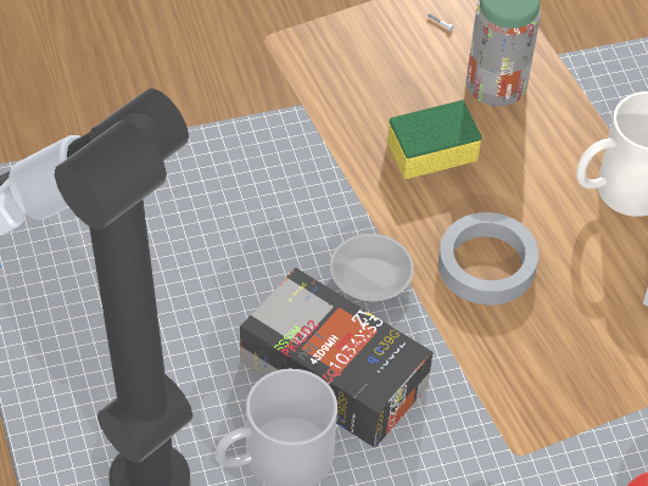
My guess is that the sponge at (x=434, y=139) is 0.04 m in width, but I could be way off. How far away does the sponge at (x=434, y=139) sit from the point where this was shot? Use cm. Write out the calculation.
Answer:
Actual size ≈ 9.5 cm
Edge pixels: (391, 150), (476, 128)
Size in the image = √((476 - 391)² + (150 - 128)²) = 88 px
Focal length ≈ 2020 px
Distance = focal length · actual size / size in the image = 2020 · 9.5 / 88 = 218.1 cm
